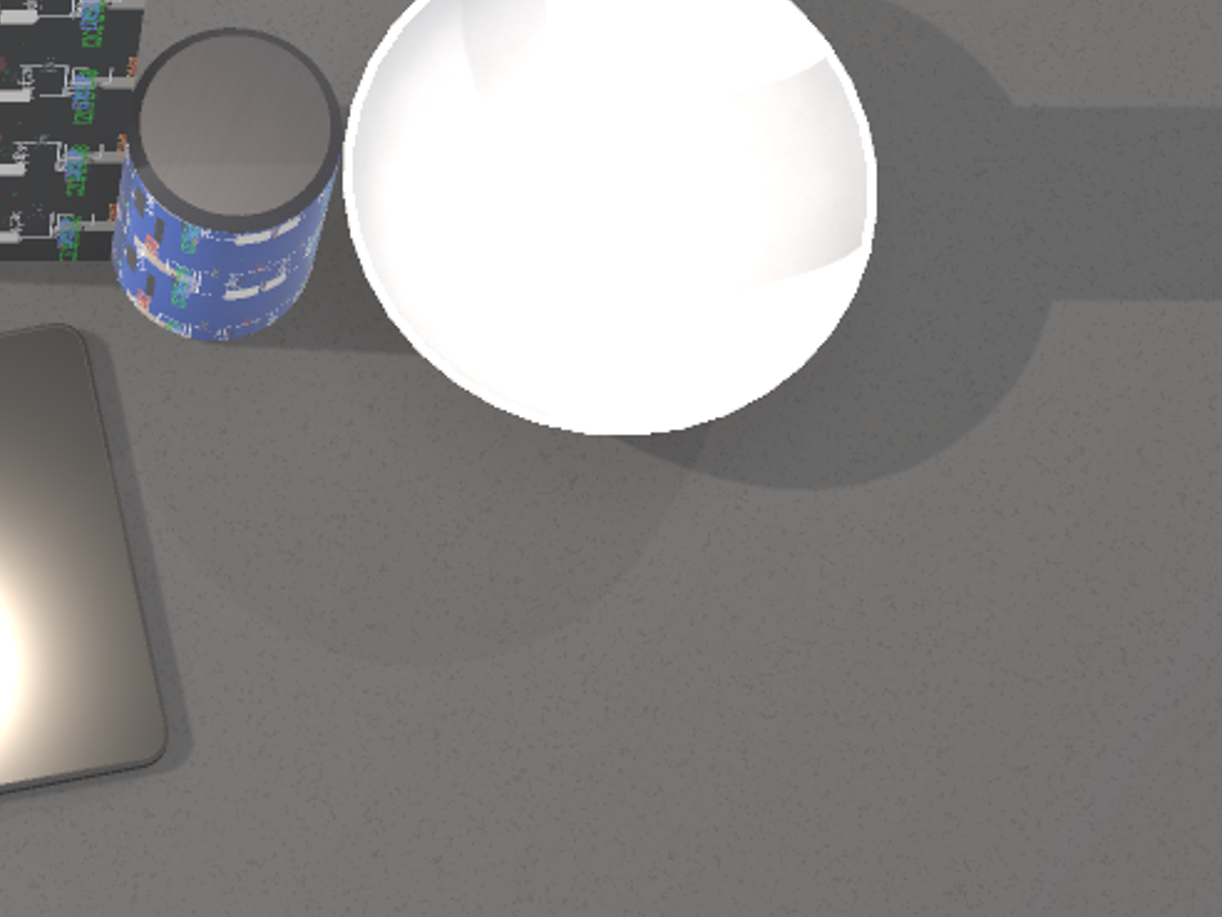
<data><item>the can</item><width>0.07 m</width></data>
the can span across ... 0.07 m
